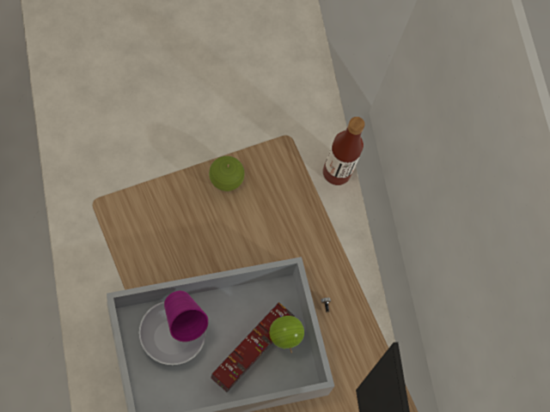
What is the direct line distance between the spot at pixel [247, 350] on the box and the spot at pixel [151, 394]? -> 20cm
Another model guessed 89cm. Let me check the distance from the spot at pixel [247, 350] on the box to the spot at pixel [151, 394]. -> 20cm
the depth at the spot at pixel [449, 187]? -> 291cm
